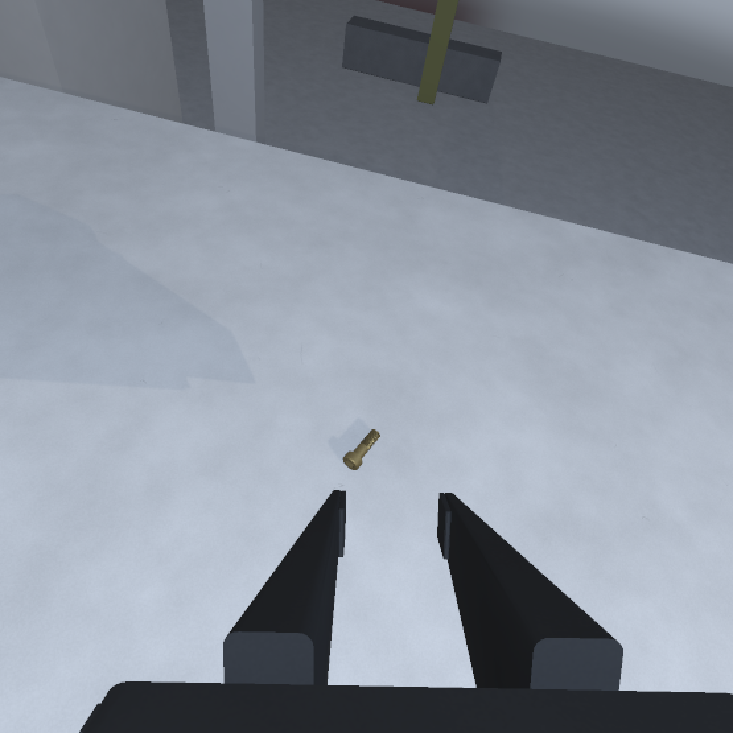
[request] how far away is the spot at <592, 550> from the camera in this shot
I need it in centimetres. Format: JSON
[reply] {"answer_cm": 24.1}
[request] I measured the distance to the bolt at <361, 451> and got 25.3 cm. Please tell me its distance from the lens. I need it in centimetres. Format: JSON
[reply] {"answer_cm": 25.3}
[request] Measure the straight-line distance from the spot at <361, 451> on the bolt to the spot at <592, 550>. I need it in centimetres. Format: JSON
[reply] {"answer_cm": 12.4}
